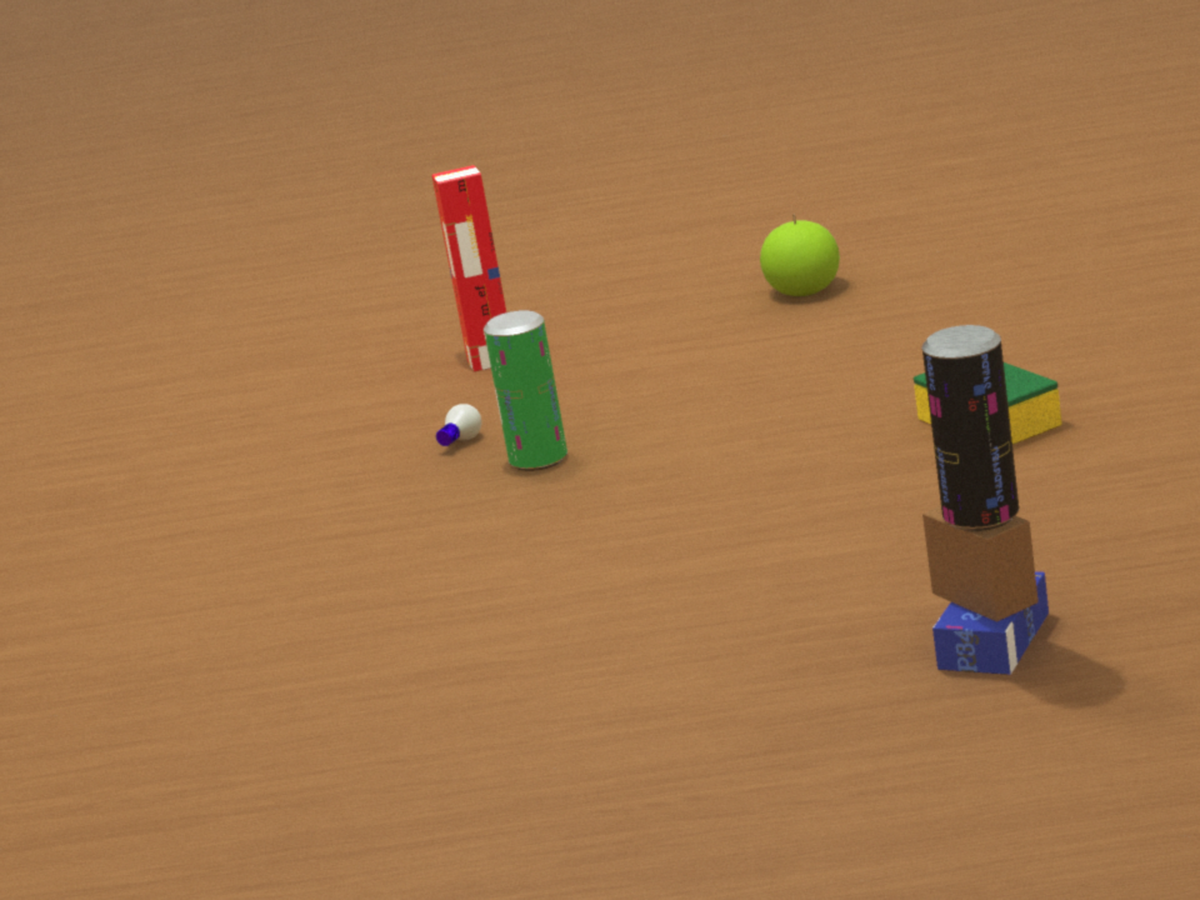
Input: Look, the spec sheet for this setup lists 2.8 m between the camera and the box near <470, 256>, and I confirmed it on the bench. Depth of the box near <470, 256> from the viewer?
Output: 2.8 m.
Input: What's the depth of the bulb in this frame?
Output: 2.63 m.
